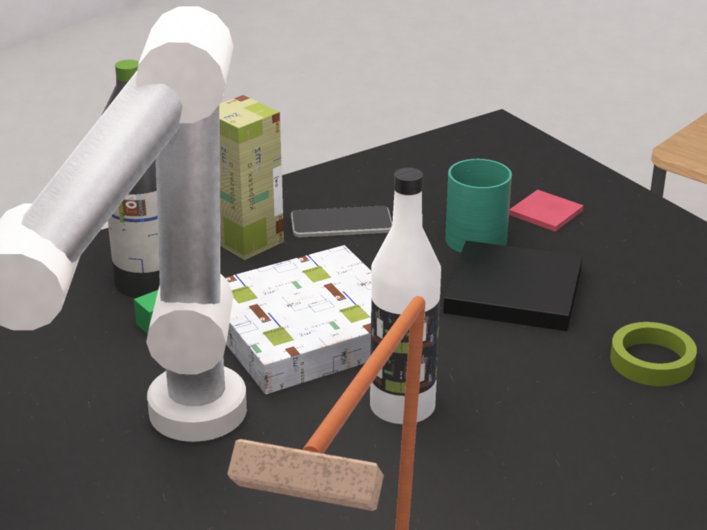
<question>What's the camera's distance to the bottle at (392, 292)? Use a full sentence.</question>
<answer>The bottle at (392, 292) sits 1.41 m from the camera.</answer>
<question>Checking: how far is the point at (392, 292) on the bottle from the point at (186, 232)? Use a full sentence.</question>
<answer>Measured point to point, the point at (392, 292) on the bottle and the point at (186, 232) are 0.23 m apart.</answer>
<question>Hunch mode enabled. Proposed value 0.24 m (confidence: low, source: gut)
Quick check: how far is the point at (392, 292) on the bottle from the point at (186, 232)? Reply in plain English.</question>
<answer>Straight-line distance, the point at (392, 292) on the bottle to the point at (186, 232): 0.23 m.</answer>
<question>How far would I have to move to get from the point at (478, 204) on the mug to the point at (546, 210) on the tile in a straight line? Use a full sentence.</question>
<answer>Measured point to point, the point at (478, 204) on the mug and the point at (546, 210) on the tile are 0.17 m apart.</answer>
